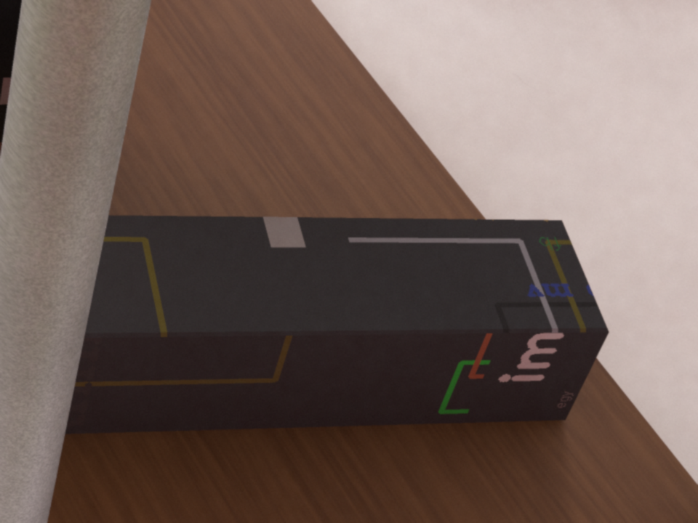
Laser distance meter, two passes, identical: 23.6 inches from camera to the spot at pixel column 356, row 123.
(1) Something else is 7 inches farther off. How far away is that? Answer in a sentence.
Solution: Going by the figure you gave, it's 30.6 inches.
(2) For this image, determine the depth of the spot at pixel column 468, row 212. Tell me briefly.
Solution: 22.9 inches.
